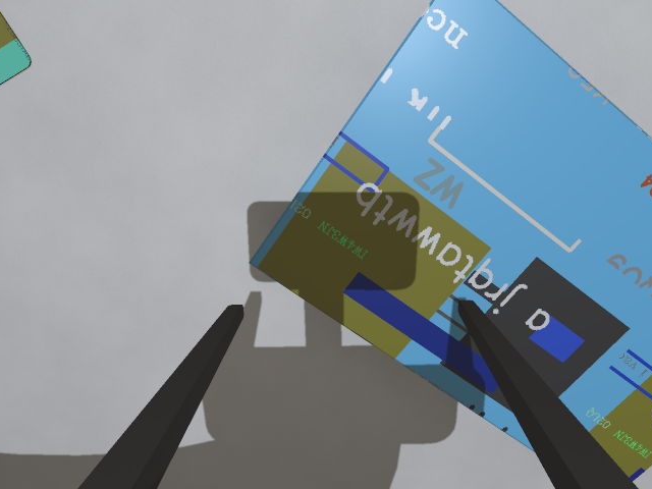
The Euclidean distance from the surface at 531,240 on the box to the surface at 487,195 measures 2.3 cm.
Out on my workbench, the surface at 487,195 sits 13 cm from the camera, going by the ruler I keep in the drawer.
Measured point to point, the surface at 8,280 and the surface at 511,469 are 25.3 cm apart.
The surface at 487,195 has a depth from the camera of 13 cm.
